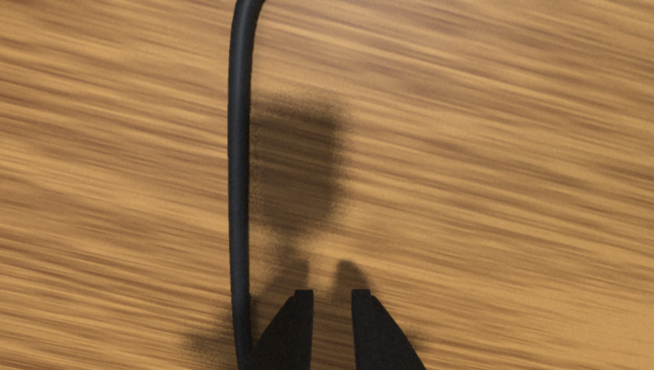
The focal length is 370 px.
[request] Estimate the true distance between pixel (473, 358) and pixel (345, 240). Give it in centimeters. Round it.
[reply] Roughly 8 cm
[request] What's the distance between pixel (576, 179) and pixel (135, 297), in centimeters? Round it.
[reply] Roughly 17 cm
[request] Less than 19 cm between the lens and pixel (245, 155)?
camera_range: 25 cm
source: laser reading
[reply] No
